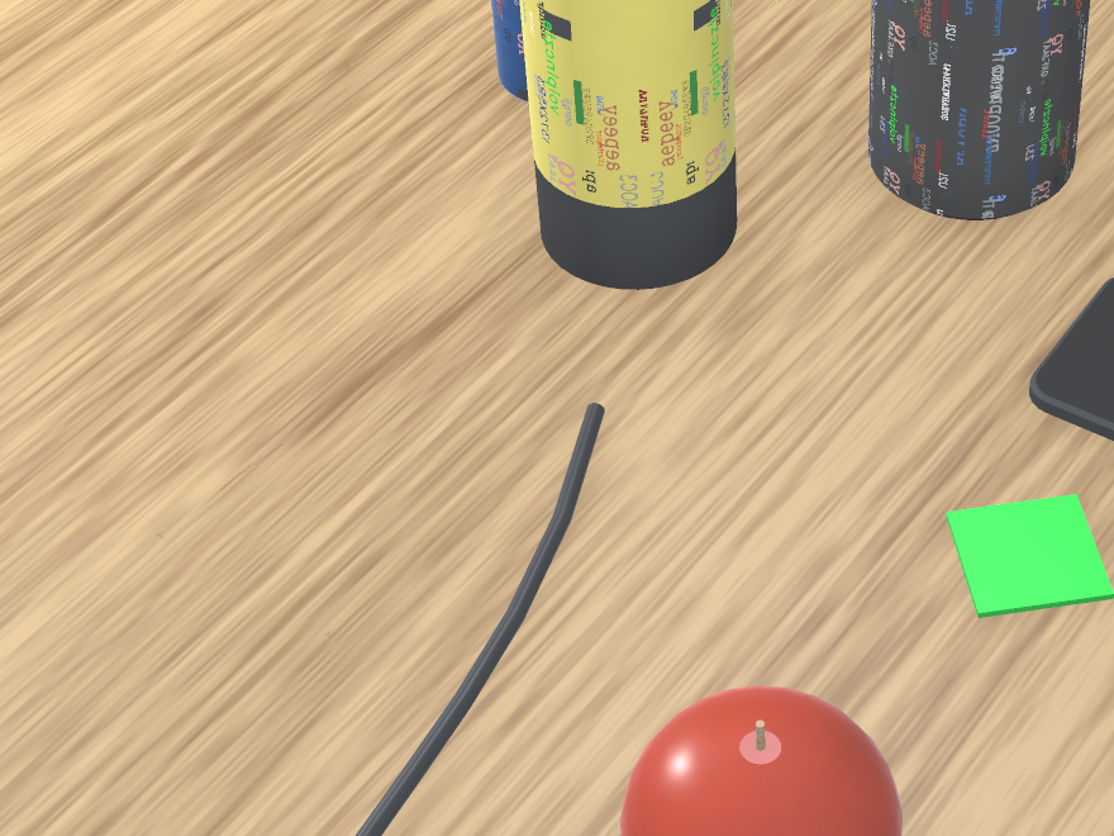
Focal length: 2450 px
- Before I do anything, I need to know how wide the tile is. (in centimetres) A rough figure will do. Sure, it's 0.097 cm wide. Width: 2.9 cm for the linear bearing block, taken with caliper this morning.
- Roughly 5 cm. The 0.097 cm figure must have the wrong number or unit.
